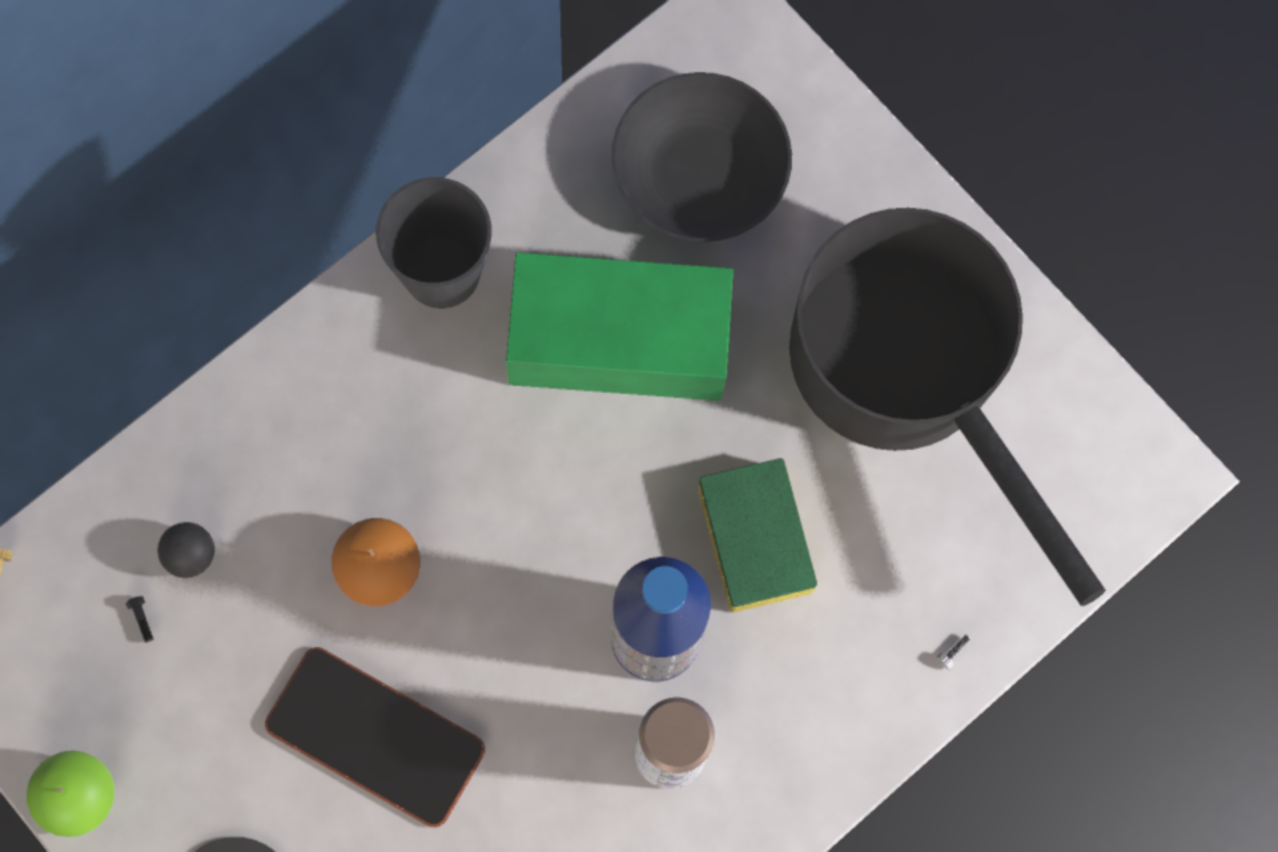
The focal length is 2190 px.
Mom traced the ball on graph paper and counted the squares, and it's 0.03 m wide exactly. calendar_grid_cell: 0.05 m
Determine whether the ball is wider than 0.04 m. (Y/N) N
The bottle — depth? 1.08 m
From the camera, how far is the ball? 1.19 m
